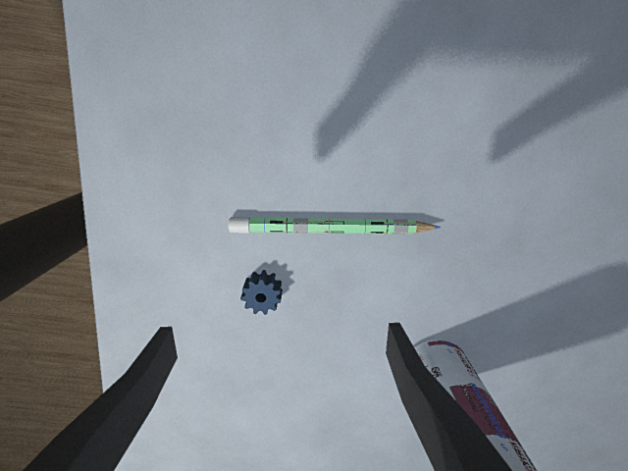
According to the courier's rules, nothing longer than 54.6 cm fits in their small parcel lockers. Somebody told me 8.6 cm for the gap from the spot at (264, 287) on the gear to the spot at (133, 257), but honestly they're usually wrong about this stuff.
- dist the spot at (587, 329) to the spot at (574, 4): 23.2 cm
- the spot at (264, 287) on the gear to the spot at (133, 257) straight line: 9.7 cm
